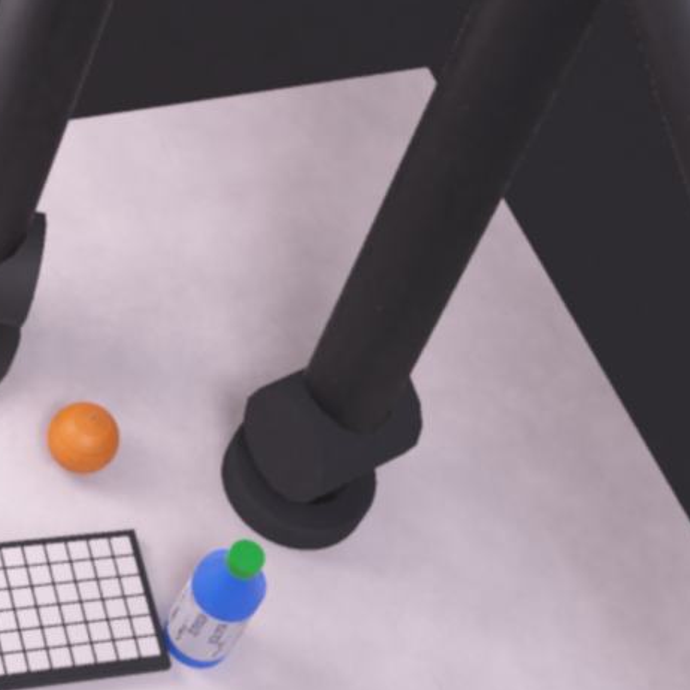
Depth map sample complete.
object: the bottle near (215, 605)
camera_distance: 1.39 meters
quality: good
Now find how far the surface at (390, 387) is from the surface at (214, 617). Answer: around 0.19 meters
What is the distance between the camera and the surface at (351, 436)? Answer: around 1.46 meters
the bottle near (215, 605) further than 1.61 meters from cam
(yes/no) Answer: no
